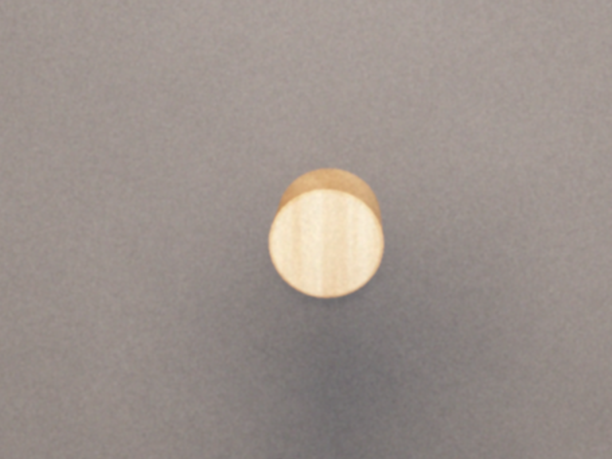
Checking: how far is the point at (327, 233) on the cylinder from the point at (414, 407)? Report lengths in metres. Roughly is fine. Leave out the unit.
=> 0.08
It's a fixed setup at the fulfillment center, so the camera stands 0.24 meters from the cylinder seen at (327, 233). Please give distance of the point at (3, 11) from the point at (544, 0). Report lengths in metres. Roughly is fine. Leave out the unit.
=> 0.16
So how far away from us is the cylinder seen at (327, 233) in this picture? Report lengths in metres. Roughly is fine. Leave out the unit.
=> 0.24
